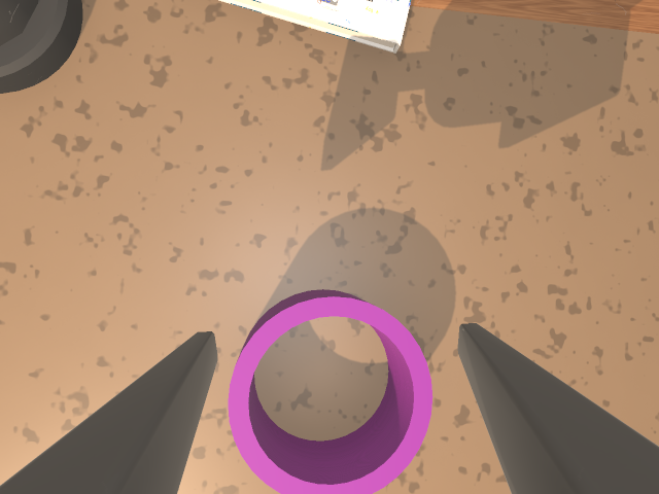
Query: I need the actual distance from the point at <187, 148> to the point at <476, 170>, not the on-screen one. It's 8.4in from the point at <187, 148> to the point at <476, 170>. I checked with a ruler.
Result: 8.4in.
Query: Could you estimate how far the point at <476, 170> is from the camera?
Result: Approximately 13.2in.
